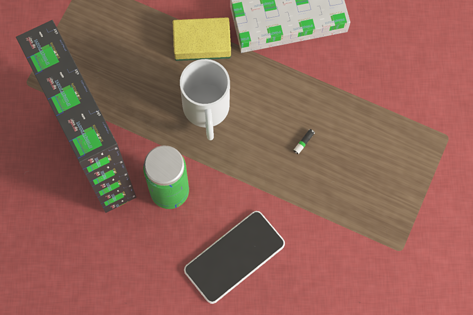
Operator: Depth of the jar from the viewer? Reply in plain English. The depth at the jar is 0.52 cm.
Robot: That 0.52 cm doesn't fit this picture. I'd estimate 134 cm.
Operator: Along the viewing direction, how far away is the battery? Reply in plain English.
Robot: Roughly 150 cm from the viewpoint.
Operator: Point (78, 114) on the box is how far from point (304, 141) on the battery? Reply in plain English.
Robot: About 42 cm, straight-line.
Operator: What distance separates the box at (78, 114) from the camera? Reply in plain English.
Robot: Roughly 122 cm from the viewpoint.
